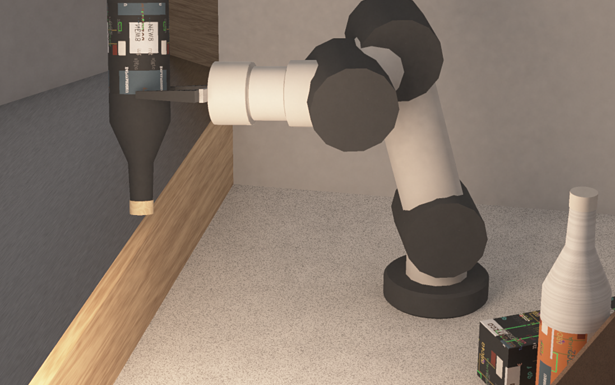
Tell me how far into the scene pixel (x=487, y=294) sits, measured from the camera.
around 226 cm

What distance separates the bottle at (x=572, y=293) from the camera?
around 185 cm

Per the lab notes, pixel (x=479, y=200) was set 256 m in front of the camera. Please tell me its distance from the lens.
I think there's been a mix-up: it looks like 256 cm, not 256 m.

